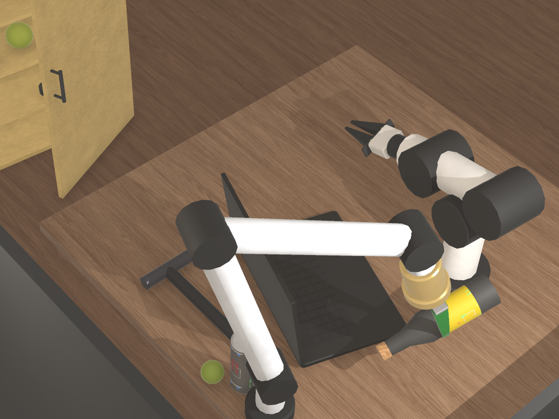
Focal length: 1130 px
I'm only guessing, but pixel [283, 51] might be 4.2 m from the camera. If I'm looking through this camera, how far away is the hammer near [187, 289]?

~2.17 m

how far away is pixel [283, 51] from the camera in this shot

~3.87 m

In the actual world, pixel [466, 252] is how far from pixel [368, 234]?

~0.49 m

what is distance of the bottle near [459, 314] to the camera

~1.98 m

